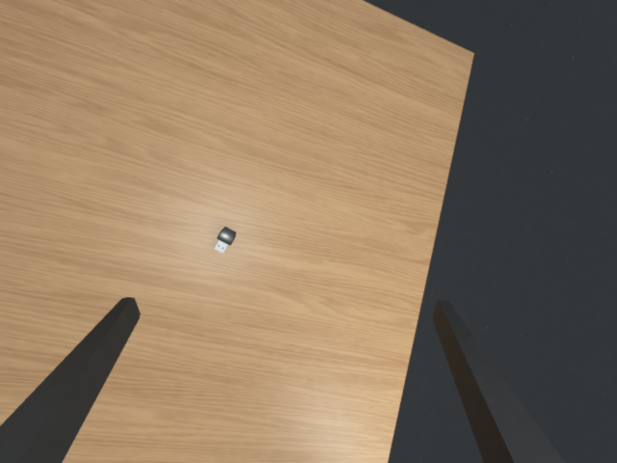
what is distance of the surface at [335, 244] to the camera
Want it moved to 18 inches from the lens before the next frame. Somewhere near 17.2 inches.
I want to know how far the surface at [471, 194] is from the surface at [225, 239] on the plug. Roughly 46.2 inches.
